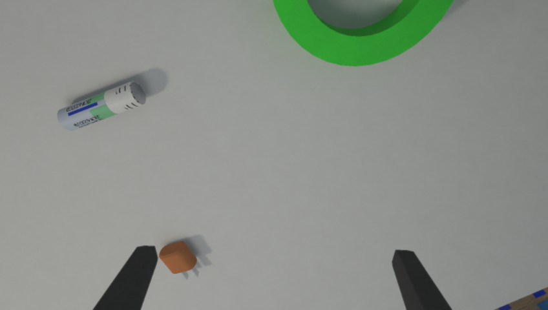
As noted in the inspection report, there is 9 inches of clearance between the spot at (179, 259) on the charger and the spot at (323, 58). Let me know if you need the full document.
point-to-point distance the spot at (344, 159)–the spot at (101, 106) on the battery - 7 inches
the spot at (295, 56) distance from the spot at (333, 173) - 4 inches
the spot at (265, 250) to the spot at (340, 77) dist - 7 inches
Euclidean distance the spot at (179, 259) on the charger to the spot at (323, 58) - 9 inches
